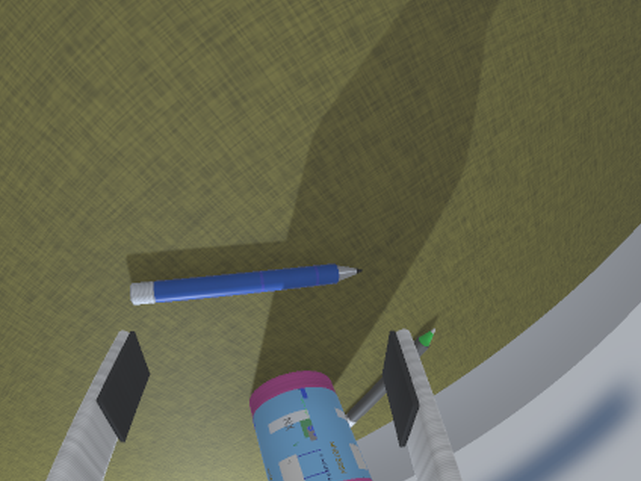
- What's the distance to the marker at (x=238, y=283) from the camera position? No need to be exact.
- 7 in
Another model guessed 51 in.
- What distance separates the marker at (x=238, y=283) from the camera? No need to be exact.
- 7 in
